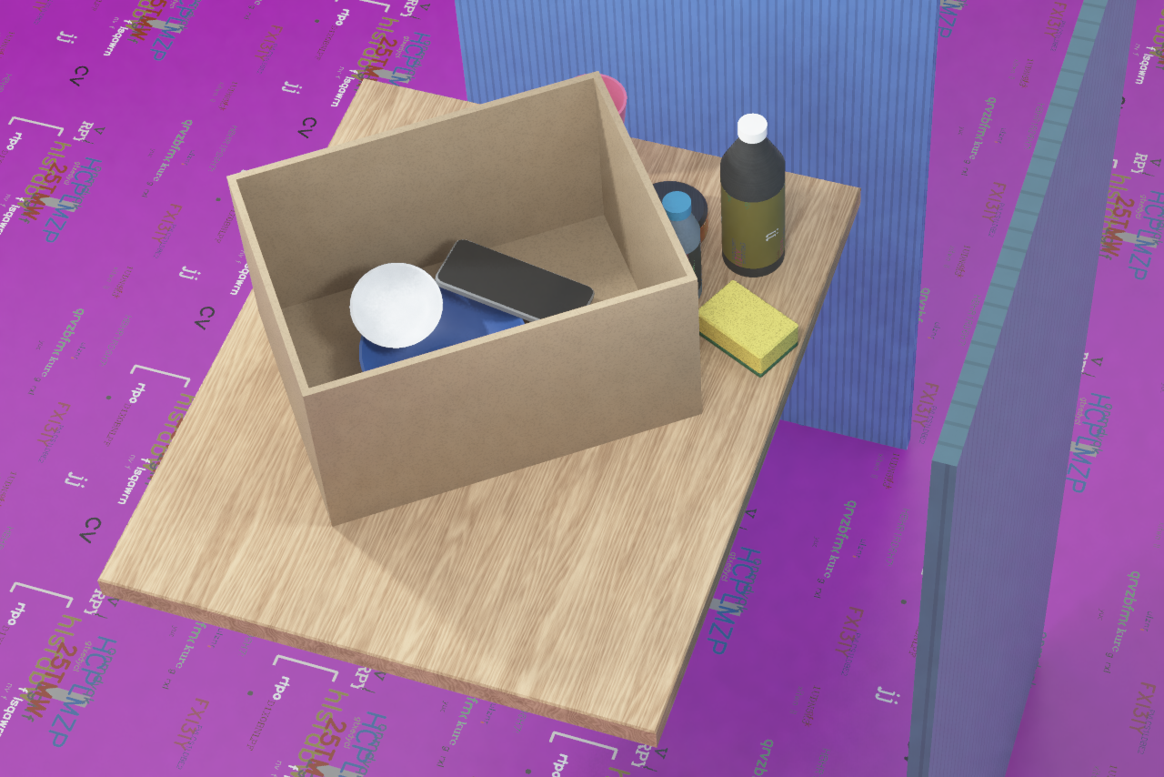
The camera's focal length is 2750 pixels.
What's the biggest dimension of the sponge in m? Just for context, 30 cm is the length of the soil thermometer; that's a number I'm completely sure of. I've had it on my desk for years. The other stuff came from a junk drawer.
0.1

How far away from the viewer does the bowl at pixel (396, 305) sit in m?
2.89

